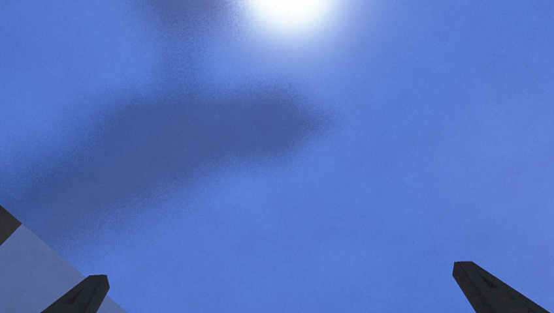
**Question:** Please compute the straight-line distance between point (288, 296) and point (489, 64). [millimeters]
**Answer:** 244

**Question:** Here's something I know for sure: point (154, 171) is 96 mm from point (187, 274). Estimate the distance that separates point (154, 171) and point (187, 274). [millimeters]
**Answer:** 96

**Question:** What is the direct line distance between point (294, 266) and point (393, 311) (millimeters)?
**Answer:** 107

